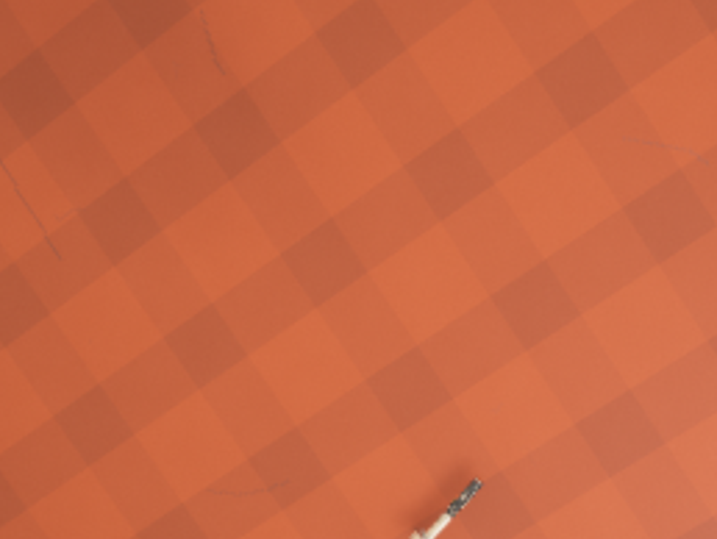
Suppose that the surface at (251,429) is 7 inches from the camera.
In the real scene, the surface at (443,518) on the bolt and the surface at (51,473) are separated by 3 inches, point to point.
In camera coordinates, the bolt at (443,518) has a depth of 6 inches.
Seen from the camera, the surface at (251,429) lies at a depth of 7 inches.
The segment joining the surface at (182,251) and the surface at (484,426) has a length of 3 inches.
